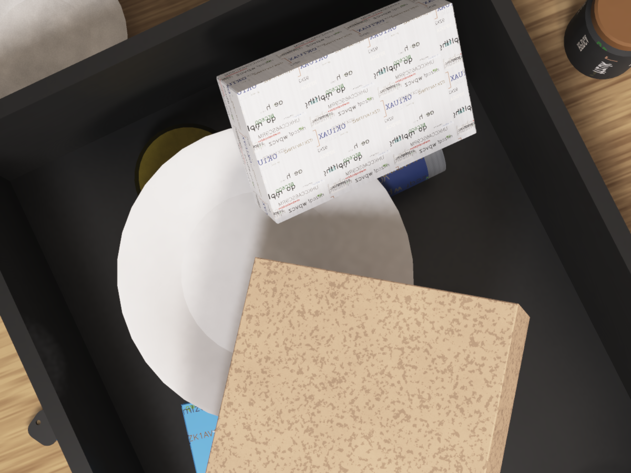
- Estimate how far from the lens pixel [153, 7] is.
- About 94.1 centimeters
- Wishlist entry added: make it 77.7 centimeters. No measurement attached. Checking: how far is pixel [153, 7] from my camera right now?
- About 94.1 centimeters
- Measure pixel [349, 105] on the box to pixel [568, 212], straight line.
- About 18.7 centimeters
